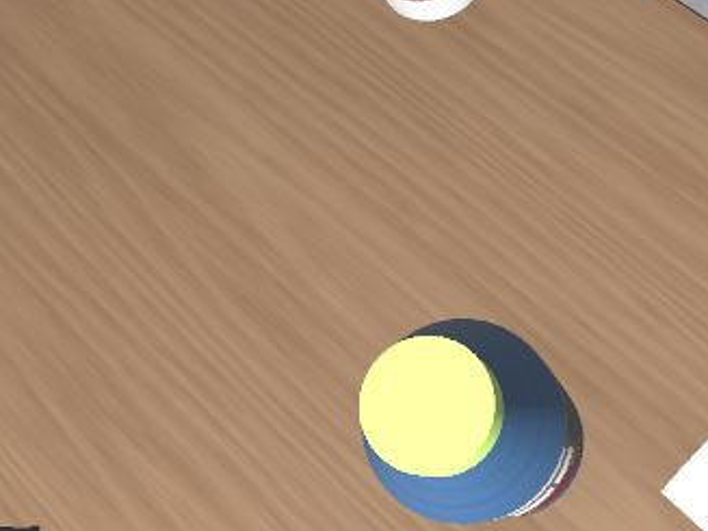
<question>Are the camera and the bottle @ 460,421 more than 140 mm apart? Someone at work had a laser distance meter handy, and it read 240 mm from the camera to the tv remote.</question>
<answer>yes</answer>
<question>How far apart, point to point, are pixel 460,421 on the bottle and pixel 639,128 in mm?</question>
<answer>roughly 171 mm</answer>
